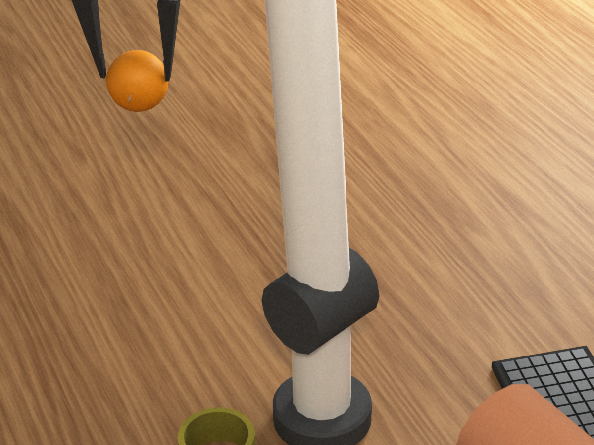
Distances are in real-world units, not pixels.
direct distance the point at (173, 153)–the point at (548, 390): 0.79m
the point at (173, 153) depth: 2.16m
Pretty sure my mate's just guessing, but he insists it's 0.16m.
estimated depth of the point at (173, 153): 2.16m
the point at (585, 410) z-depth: 1.63m
